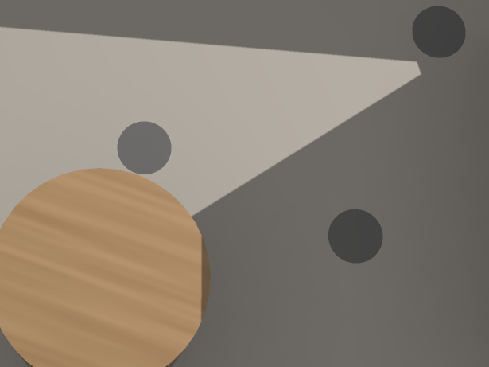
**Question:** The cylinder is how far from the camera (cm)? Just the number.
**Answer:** 27.6

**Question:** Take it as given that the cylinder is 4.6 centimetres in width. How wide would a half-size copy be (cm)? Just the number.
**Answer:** 2.3

